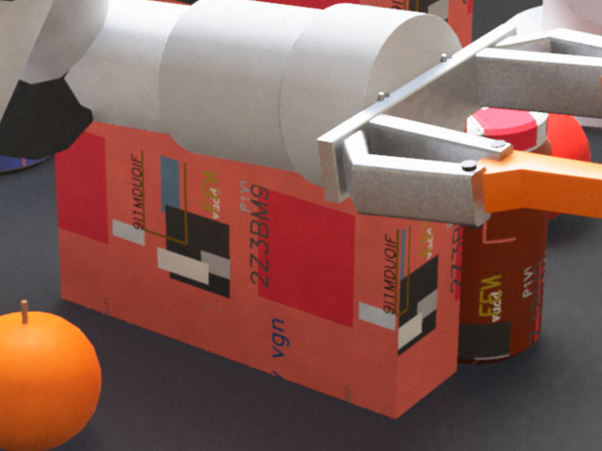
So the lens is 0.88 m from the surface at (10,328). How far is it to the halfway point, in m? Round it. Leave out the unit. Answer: 0.44
